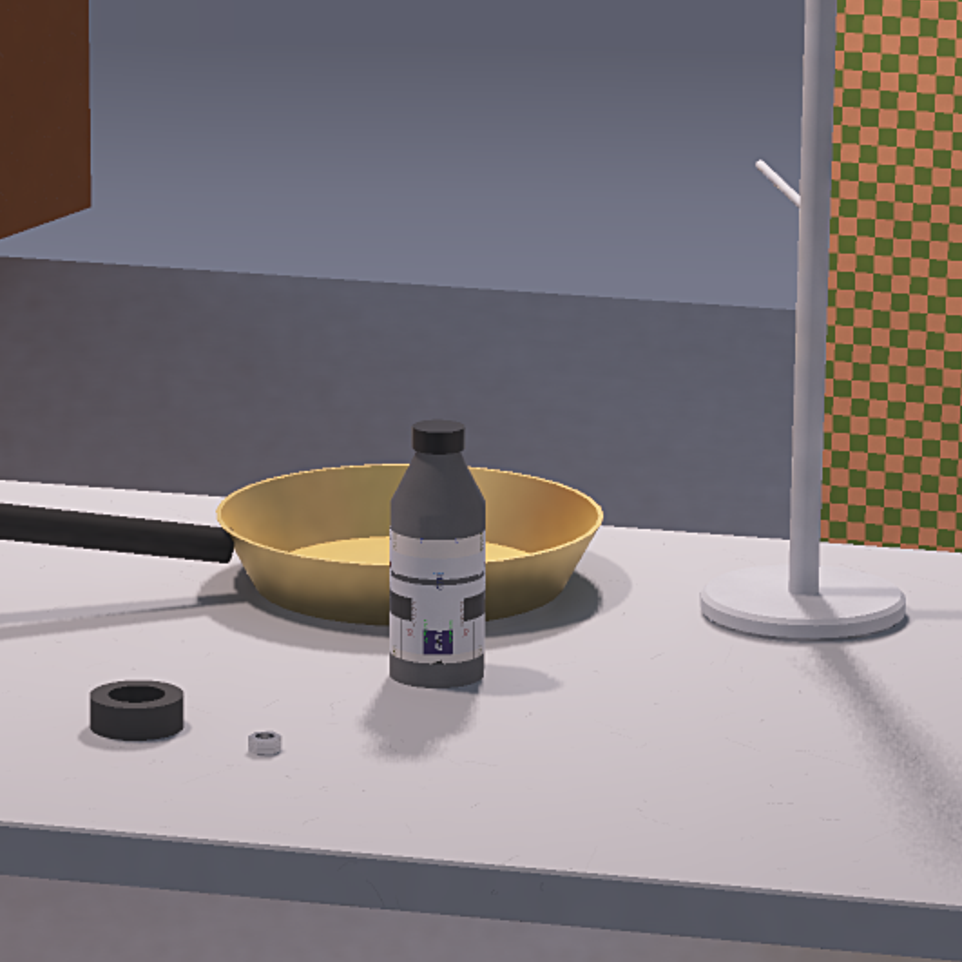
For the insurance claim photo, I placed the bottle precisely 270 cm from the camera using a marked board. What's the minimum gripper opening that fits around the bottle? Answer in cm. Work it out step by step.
Distance from the camera ≈ 270.0 cm (given)
Edges: (390, 554), (484, 554)
Size in the image = 484 - 390 = 94 px
Focal length ≈ 4580 px
Real size = distance from the camera · size in the image / focal length = 270.0 · 94 / 4580 = 5.5 cm
